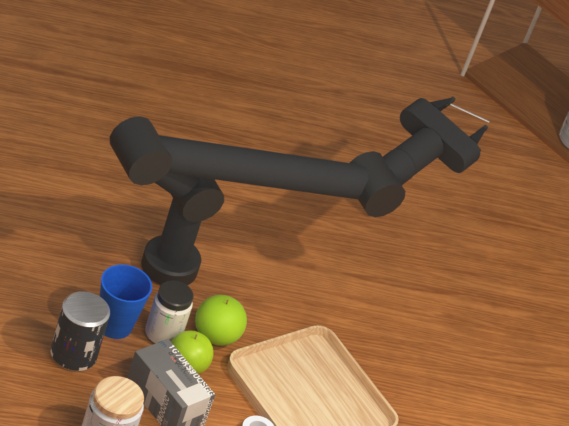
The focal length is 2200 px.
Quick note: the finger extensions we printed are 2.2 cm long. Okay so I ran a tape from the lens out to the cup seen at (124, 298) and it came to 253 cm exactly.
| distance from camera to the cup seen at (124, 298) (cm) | 253 |
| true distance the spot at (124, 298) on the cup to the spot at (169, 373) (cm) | 14 |
